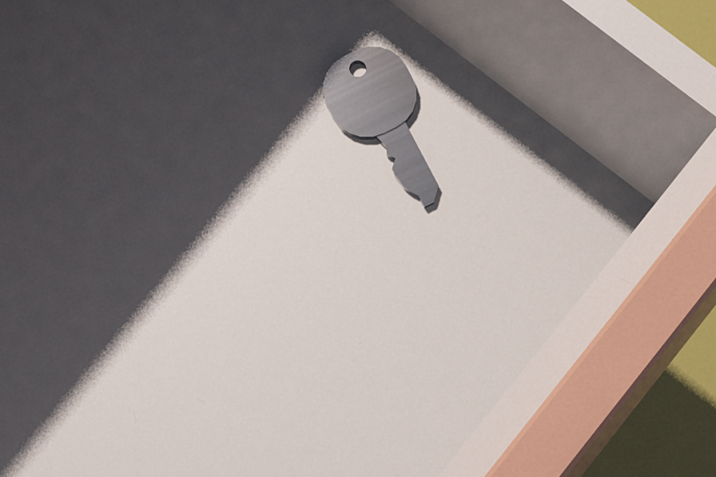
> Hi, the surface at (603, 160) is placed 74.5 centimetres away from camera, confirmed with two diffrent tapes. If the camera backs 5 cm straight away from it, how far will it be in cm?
79.5
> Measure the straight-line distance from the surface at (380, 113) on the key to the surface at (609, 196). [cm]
6.5
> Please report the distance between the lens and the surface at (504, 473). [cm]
60.1
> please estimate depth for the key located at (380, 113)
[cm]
74.9
